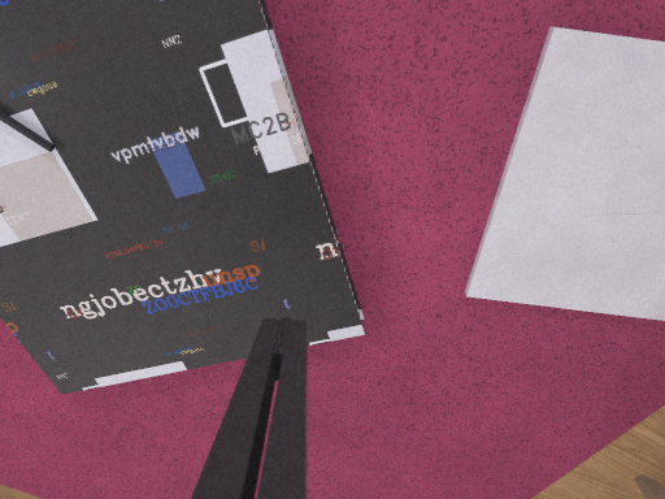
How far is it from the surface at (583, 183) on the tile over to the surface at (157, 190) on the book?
Around 16.1 centimetres, point to point.
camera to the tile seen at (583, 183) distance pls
16.1 centimetres from the camera.
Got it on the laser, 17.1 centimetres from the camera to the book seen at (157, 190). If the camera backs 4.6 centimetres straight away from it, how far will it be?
That comes to 21.7 centimetres.
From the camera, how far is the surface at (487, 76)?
The depth is 15.8 centimetres.
